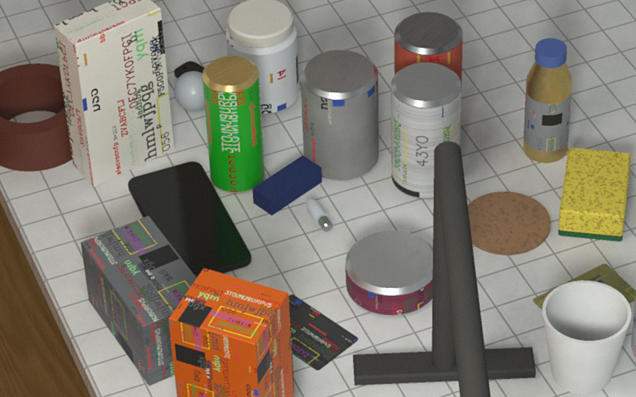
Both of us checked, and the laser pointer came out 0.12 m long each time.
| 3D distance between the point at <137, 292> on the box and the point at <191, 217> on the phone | 0.19 m |
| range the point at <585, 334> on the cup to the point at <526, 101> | 0.28 m |
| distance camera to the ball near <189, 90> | 2.16 m |
